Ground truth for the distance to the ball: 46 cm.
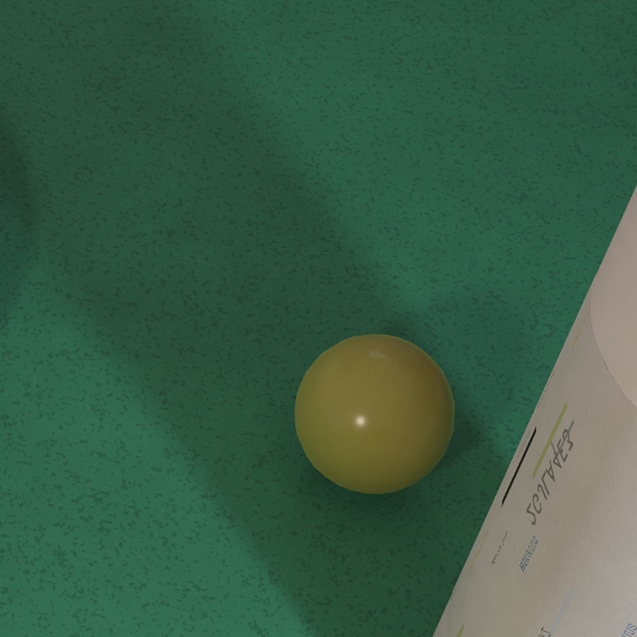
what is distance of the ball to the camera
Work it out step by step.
Depth = 46.0 cm (given)
No estimate is needed, so the answer is 46.0 cm.
